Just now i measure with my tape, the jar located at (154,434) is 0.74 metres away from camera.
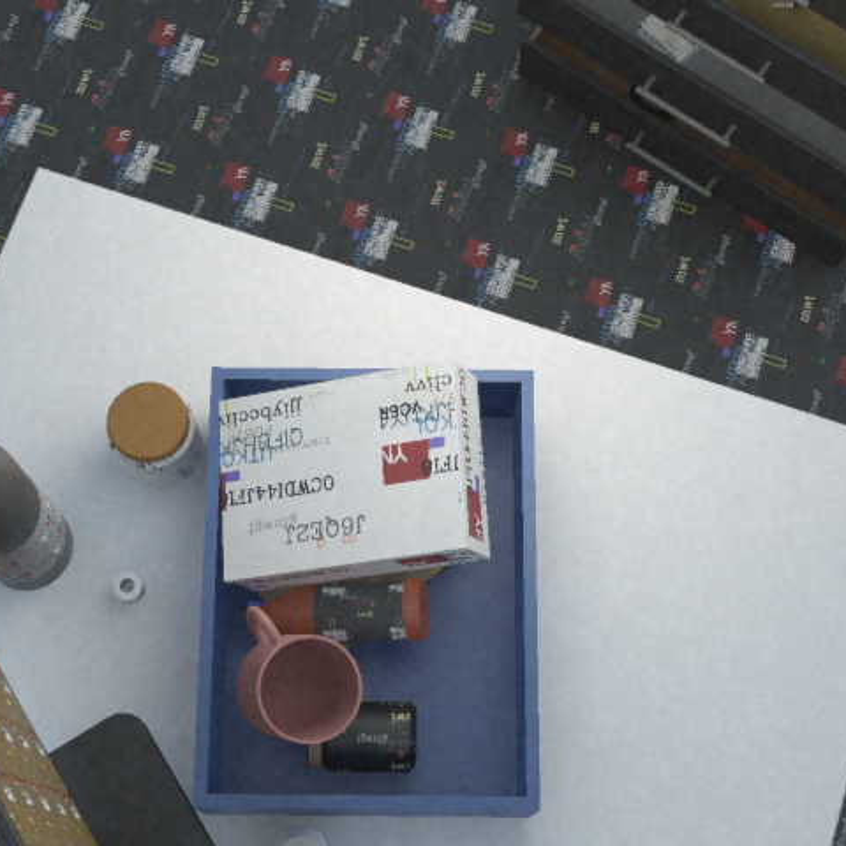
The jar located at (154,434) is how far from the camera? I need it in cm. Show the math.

Distance = 74.0 cm, as given
So the depth is 74.0 cm.
